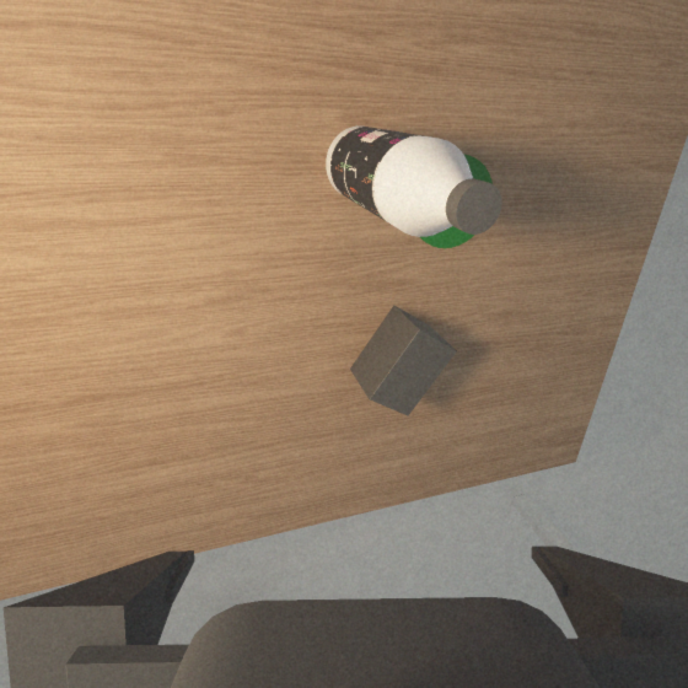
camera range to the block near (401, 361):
487 millimetres.
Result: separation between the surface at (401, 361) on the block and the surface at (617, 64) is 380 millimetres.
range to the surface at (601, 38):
457 millimetres.
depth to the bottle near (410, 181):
292 millimetres.
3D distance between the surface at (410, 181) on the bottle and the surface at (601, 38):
336 millimetres.
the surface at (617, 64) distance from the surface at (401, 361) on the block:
380 millimetres.
